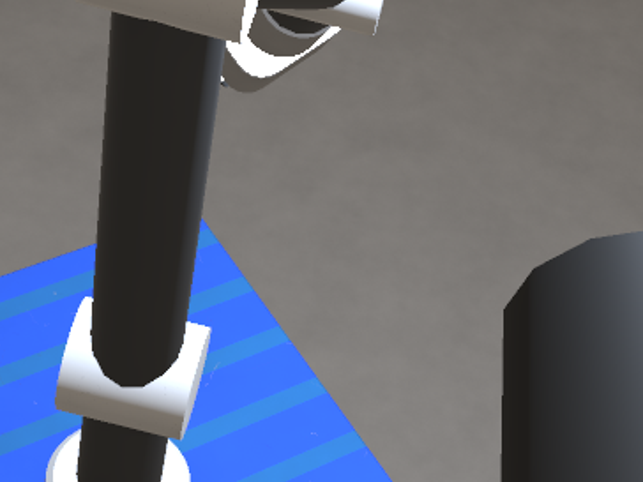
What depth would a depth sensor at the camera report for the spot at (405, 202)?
approx. 2360 millimetres
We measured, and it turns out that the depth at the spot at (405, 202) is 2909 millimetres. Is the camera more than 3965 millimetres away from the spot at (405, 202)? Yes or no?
no
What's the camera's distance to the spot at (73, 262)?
approx. 1560 millimetres
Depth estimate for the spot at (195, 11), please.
approx. 925 millimetres
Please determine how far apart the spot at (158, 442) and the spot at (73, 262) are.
approx. 289 millimetres
